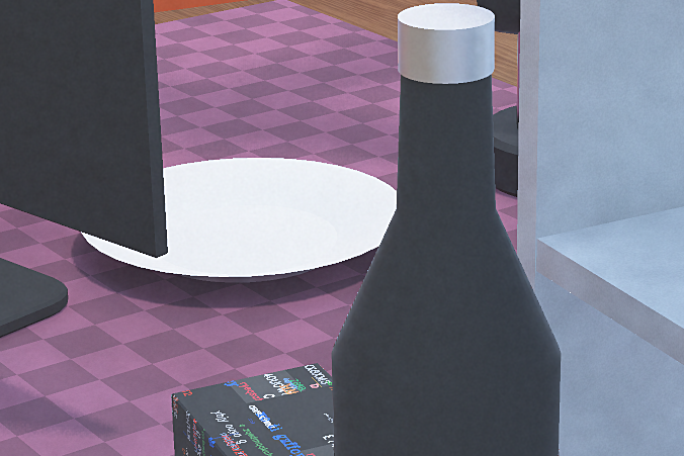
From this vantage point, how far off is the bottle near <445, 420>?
about 64.3 centimetres
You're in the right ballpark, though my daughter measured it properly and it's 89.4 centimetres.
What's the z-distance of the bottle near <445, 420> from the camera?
89.4 centimetres
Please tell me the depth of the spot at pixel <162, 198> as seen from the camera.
about 136.3 centimetres
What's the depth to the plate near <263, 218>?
about 179.8 centimetres
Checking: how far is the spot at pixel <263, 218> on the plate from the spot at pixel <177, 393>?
about 56.4 centimetres
